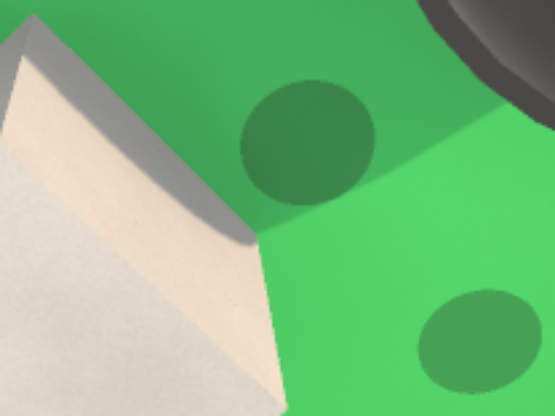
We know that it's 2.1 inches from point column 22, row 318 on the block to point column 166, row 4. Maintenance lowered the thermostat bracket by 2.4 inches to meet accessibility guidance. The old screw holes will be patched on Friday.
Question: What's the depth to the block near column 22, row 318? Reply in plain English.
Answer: The camera depth at the block near column 22, row 318 is 5.2 inches.

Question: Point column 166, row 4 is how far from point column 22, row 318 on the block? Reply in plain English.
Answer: The segment joining point column 22, row 318 on the block and point column 166, row 4 has a length of 2.1 inches.

